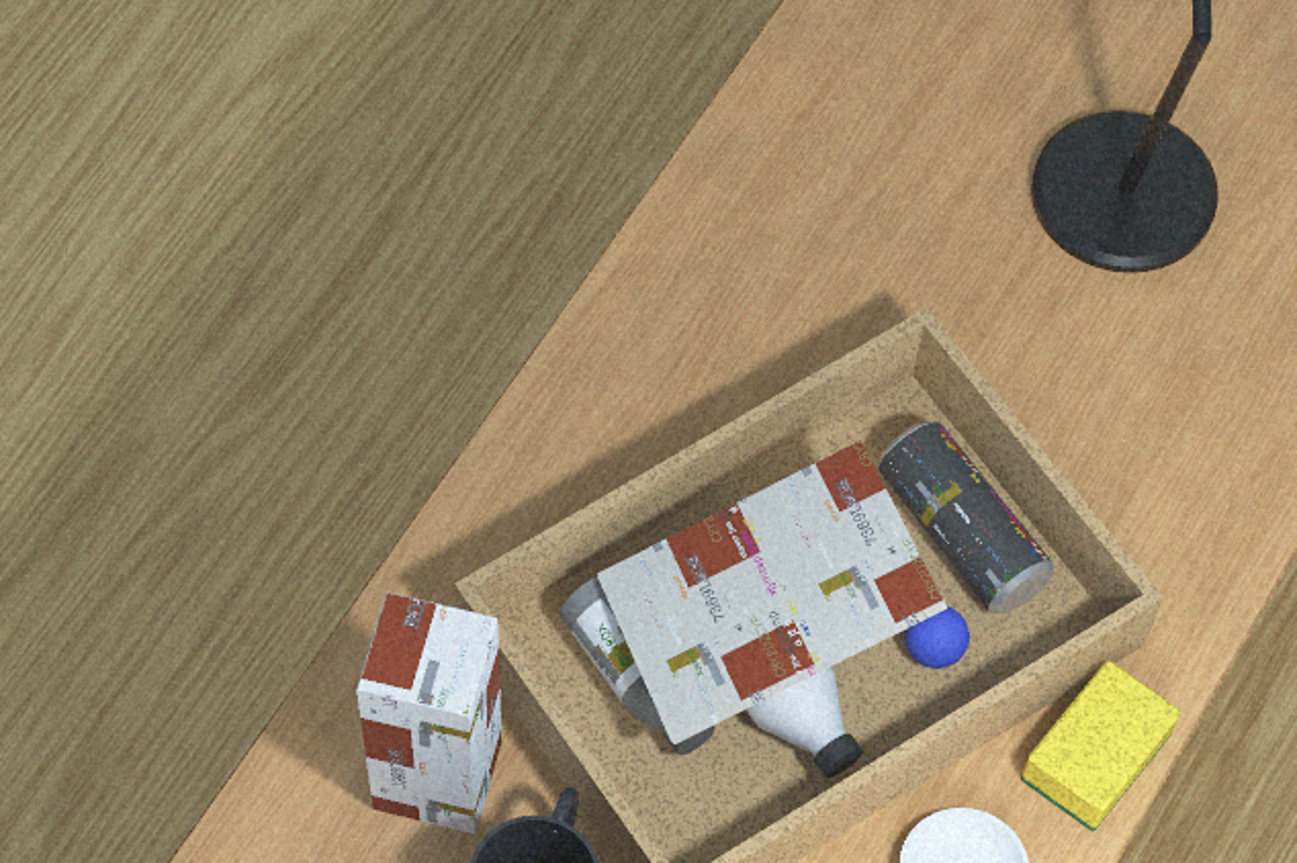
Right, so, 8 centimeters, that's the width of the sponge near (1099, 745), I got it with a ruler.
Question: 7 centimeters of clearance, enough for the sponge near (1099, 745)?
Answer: Nope

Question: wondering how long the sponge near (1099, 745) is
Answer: ~12 centimeters

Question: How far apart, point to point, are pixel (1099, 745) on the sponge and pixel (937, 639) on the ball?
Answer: ~16 centimeters

